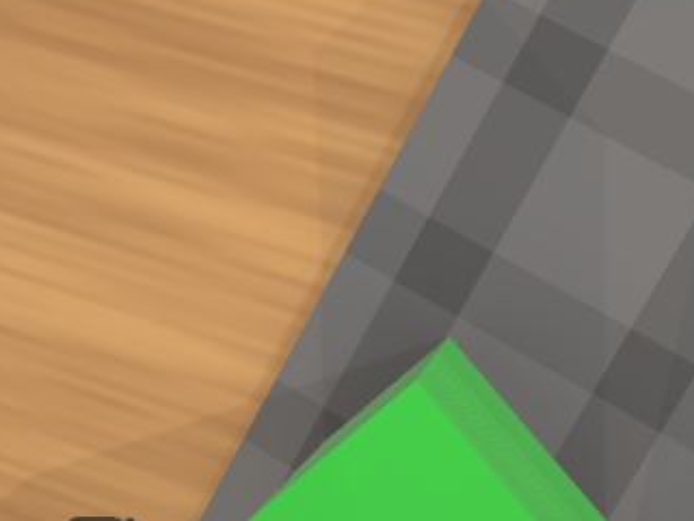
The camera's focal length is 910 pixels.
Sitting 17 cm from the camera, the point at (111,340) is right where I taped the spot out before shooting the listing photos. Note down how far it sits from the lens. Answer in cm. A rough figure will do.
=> 17 cm
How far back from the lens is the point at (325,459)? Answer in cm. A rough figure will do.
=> 11 cm
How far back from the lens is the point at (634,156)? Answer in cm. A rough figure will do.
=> 15 cm
